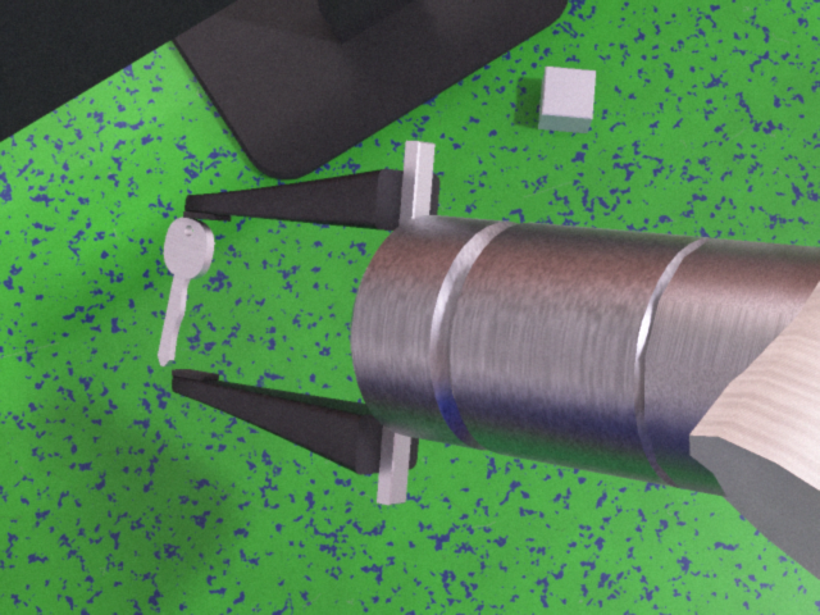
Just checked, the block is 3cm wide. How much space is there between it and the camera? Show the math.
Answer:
Actual size = 3.0 cm (your figure)
Edge pixels: (541, 97), (592, 102)
Size in pixels = sqrt((592 - 541)**2 + (102 - 97)**2) = 51 px
Focal length ~ 1720 px
Depth = focal length * actual size / size in pixels = 1720 * 3.0 / 51 = 101.2 cm
